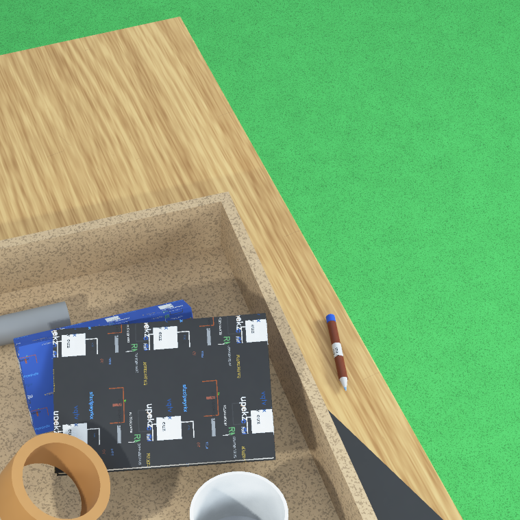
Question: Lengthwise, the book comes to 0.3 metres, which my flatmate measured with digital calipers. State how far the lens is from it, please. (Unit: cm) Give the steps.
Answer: Actual size ≈ 30.0 cm (as stated)
Edge pixels: (53, 402), (270, 386)
Apparent size = √((270 − 53)² + (402 − 386)²) = 218 px
Focal length ≈ 1350 px
Distance = focal length × actual size / apparent size = 1350 × 30.0 / 218 = 185.8 cm
